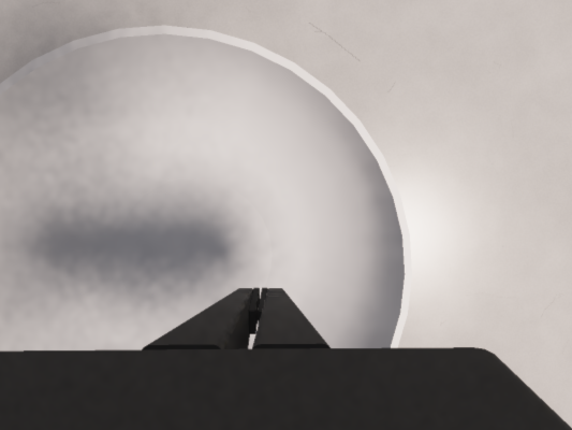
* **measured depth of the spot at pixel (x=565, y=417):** 225 millimetres
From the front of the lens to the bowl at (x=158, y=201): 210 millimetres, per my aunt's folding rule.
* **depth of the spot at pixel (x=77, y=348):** 204 millimetres
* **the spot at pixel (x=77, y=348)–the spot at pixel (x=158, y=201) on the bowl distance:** 84 millimetres
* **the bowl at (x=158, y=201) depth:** 210 millimetres
